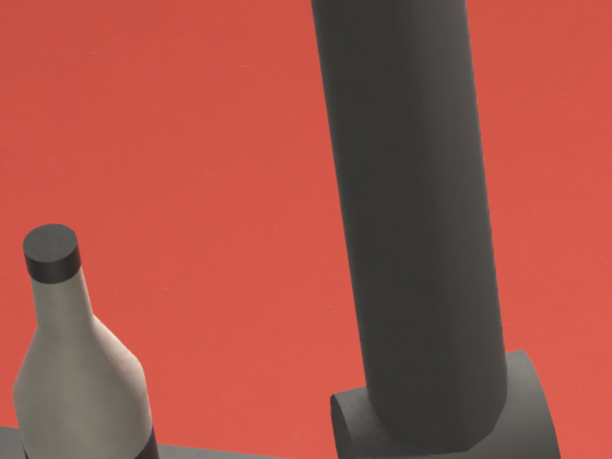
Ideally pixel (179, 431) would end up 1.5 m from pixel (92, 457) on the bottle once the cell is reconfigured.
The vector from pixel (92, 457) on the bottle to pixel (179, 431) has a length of 1.14 m.
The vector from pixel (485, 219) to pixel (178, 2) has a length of 1.68 m.
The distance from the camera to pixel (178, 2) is 3.38 m.
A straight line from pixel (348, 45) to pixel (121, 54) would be 1.7 m long.
